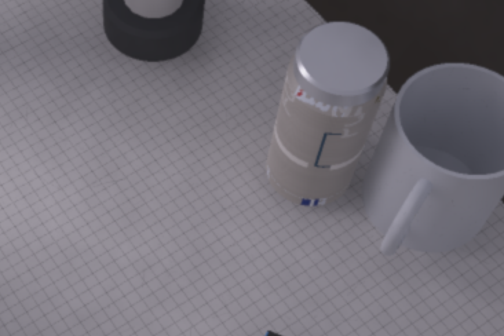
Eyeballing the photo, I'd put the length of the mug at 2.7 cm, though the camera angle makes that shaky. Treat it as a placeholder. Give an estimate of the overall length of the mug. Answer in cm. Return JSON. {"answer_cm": 13.5}
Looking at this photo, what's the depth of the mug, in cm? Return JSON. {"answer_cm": 66.3}
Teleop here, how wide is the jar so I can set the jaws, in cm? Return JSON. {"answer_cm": 5.7}
